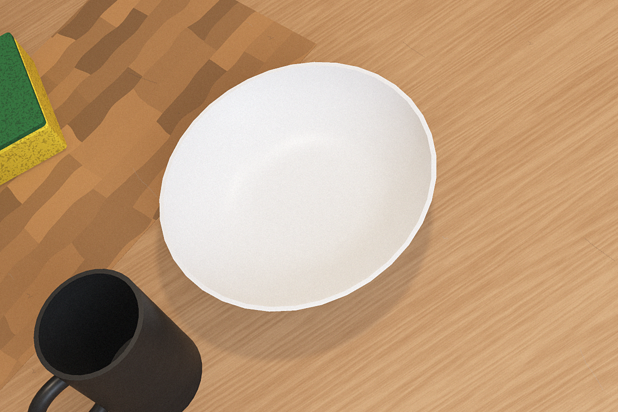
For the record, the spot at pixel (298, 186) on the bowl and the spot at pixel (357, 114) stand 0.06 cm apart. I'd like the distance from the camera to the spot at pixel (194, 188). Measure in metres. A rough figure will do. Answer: Looks like 0.64 m.
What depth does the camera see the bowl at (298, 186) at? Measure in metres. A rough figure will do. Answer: It's about 0.64 m away.
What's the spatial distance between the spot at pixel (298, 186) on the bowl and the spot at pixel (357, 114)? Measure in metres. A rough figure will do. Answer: It looks closer to 0.06 m, so I'd double-check that 0.06 cm.
